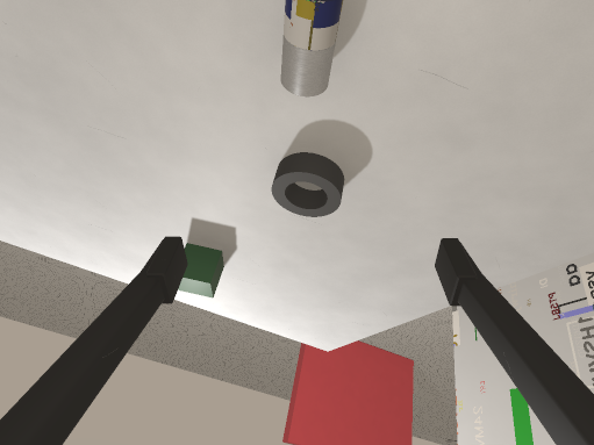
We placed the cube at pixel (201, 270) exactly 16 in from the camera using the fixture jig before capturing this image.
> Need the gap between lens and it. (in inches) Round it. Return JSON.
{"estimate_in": 16}
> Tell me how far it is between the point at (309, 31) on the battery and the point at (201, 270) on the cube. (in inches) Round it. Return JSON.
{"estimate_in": 11}
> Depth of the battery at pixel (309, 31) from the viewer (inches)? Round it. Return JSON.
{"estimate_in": 7}
